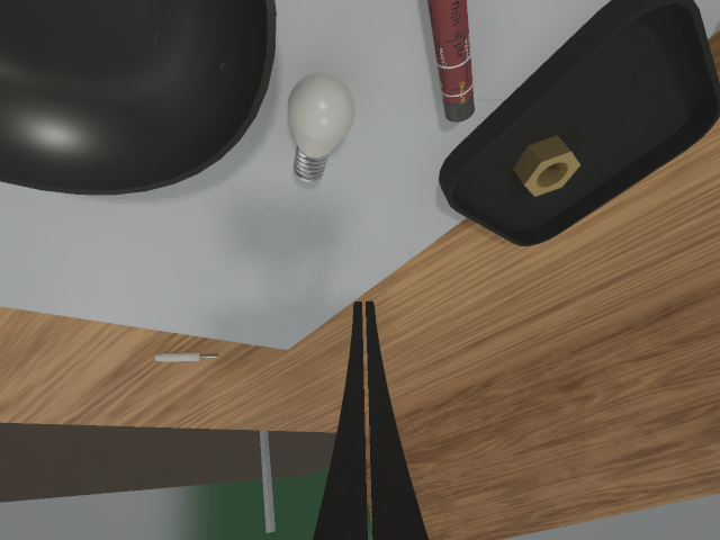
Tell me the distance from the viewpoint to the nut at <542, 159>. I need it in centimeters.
approximately 23.1 cm
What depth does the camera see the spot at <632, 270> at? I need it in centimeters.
approximately 44.7 cm
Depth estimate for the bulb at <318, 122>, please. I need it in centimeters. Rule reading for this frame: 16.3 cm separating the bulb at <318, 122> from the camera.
16.3 cm
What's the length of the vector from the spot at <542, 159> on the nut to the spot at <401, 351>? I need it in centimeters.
approximately 32.4 cm
